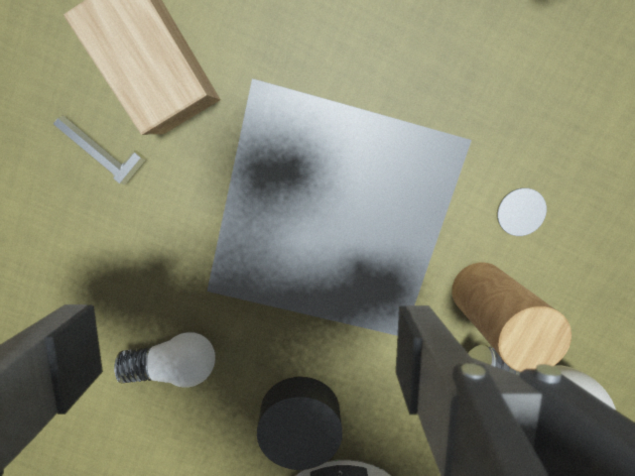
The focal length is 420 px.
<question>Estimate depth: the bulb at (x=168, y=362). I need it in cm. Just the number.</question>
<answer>20.5</answer>
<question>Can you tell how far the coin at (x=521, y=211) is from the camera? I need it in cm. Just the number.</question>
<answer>21.3</answer>
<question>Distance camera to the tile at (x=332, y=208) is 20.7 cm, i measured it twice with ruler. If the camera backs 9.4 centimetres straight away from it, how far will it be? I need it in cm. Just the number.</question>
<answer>30.1</answer>
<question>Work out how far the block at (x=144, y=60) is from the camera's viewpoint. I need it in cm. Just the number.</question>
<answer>16.5</answer>
